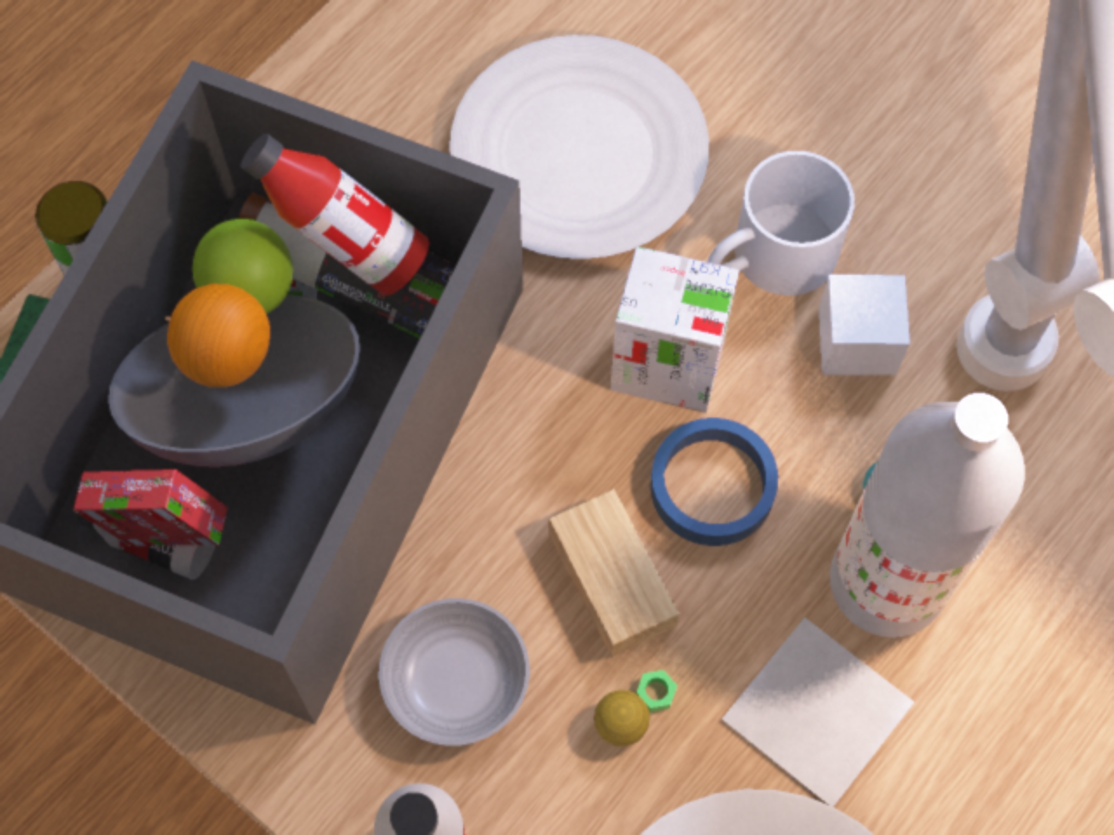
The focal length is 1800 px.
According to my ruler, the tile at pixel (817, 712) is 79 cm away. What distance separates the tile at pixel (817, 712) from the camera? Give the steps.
Depth ≈ 79.0 cm (your figure)
Answer: 79.0 cm
